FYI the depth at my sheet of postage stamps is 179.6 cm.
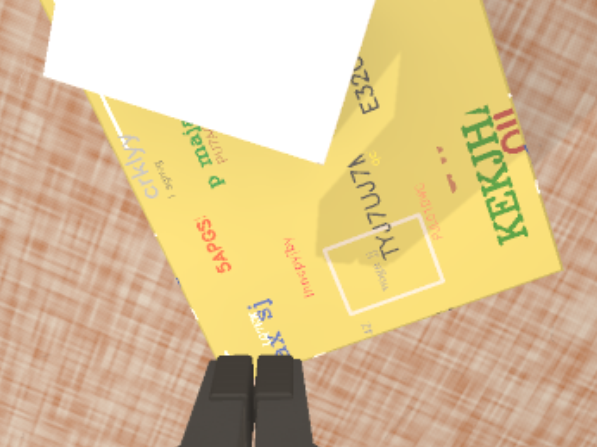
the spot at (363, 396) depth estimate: 28.3 cm
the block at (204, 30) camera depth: 14 cm
